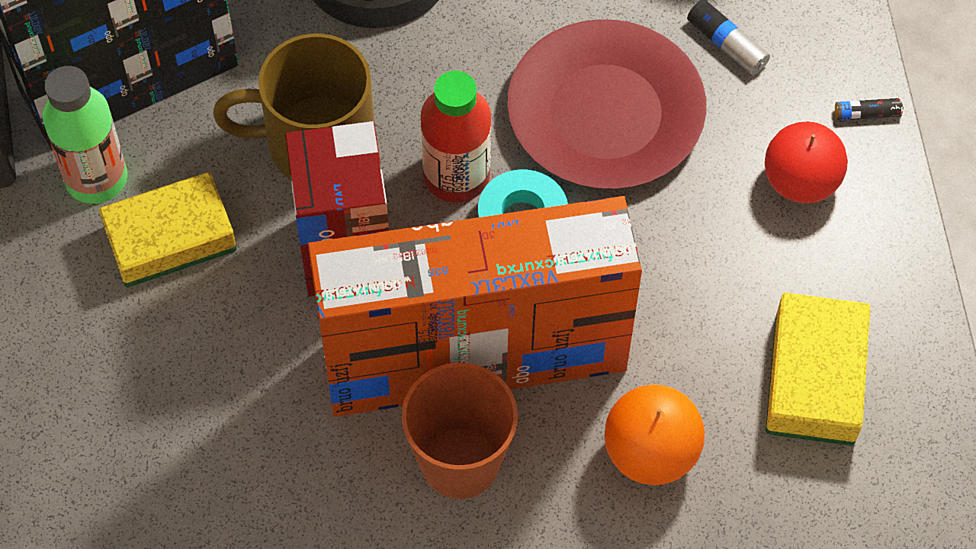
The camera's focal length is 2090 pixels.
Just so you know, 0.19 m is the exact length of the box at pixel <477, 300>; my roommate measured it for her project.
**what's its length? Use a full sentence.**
The span of the box at pixel <477, 300> along its longest direction is 0.19 m.

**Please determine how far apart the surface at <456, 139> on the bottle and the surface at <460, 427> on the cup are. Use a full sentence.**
The straight-line distance between the surface at <456, 139> on the bottle and the surface at <460, 427> on the cup is 0.18 m.

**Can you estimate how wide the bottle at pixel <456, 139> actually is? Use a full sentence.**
The span of the bottle at pixel <456, 139> from edge to edge is 0.04 m.

